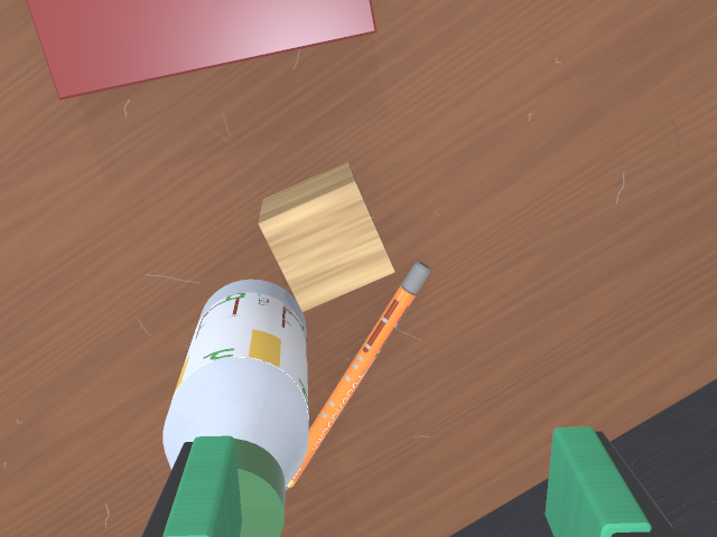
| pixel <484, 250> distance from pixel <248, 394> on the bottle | 12.6cm. |
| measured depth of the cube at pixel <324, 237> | 24.5cm. |
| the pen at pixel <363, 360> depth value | 29.3cm. |
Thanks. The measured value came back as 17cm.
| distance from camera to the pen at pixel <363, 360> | 17cm. |
